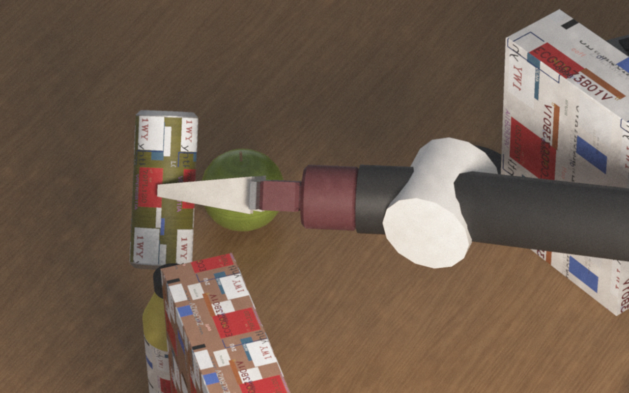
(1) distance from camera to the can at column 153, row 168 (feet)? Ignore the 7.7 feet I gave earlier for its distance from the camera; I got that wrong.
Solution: 7 feet
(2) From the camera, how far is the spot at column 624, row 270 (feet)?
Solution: 7.2 feet
